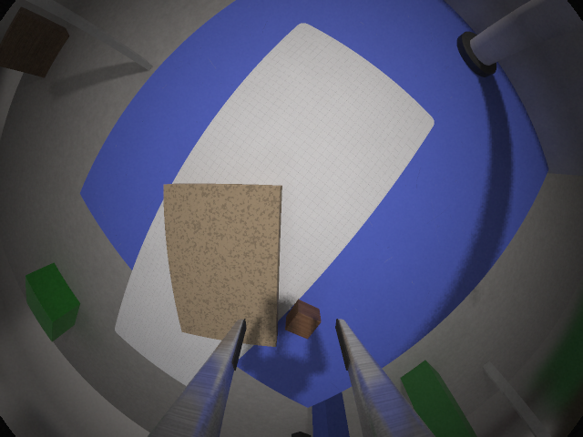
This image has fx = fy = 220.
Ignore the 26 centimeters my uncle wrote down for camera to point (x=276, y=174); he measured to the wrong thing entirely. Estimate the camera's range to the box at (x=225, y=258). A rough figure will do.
26 centimeters
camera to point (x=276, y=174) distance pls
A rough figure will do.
27 centimeters
